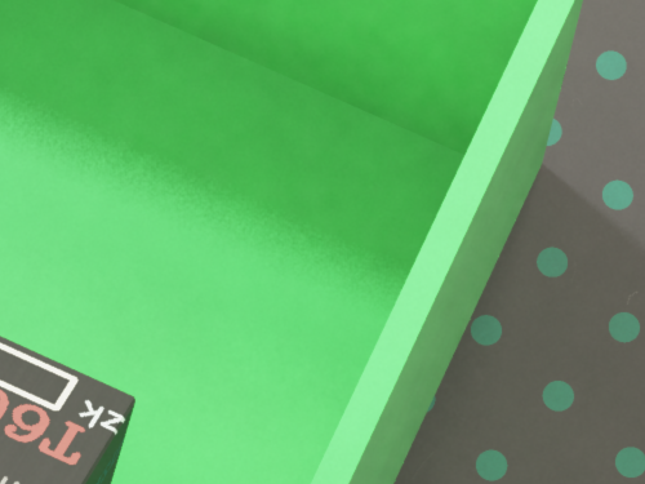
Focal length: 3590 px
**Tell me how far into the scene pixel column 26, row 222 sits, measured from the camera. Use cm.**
About 104.9 cm.

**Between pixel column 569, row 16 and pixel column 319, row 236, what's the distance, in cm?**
About 17 cm.

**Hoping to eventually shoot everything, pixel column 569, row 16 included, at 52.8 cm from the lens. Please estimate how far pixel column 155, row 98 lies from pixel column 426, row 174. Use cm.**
About 8.3 cm.

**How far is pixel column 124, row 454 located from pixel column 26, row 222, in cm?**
About 7.5 cm.

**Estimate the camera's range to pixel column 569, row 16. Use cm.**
About 90.1 cm.

